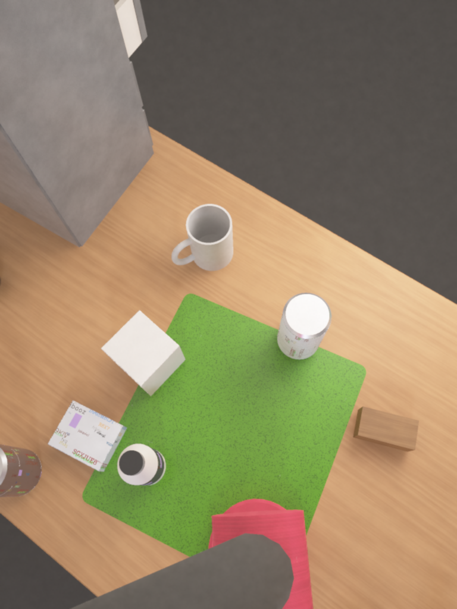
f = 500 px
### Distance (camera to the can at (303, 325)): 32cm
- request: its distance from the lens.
32cm.

